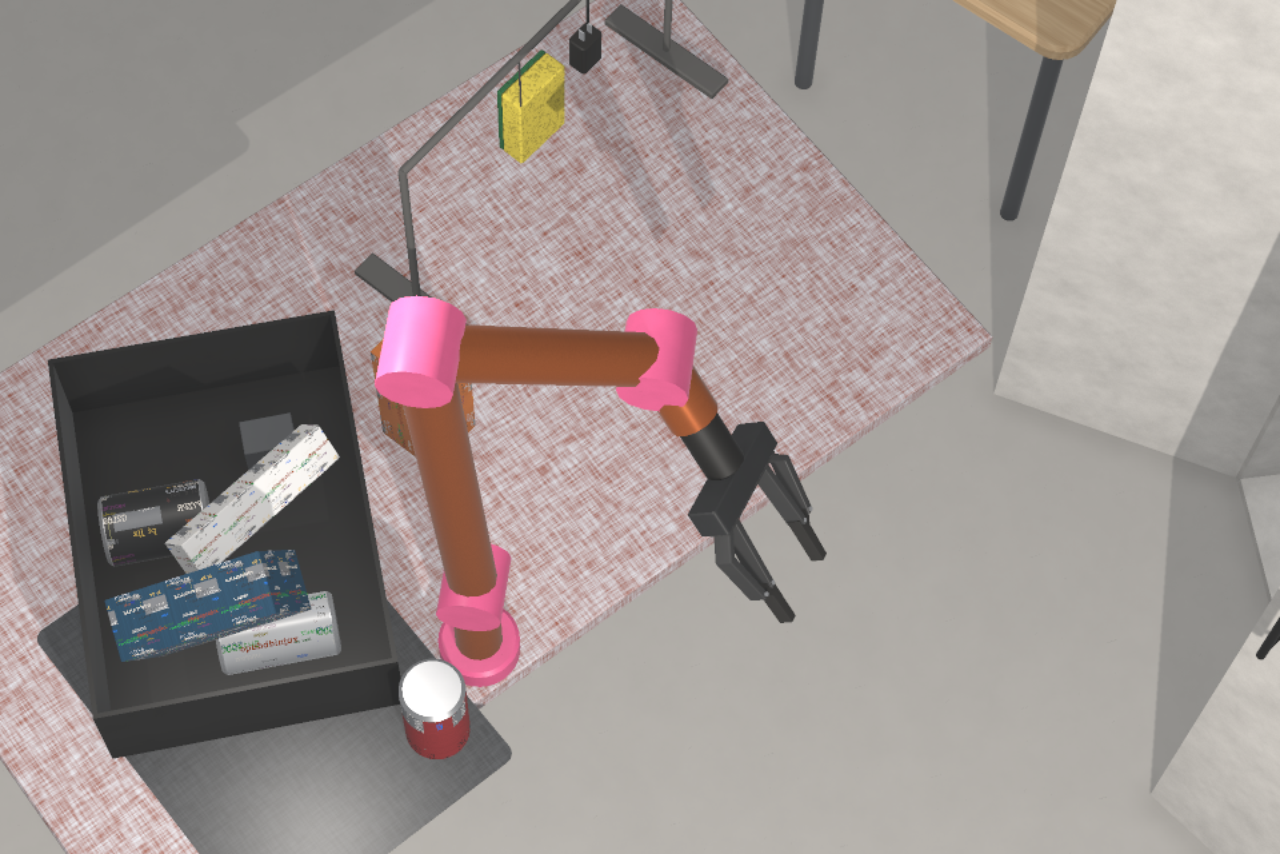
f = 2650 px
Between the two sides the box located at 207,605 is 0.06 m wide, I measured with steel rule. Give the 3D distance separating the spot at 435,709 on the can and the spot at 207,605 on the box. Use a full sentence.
The vector from the spot at 435,709 on the can to the spot at 207,605 on the box has a length of 0.21 m.
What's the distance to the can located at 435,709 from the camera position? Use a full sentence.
The camera is separated from the can located at 435,709 by 2.26 m.
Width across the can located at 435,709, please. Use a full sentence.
The physical width of the can located at 435,709 comes out to 0.06 m.
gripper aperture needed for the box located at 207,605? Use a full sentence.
The physical width of the box located at 207,605 comes out to 0.06 m.
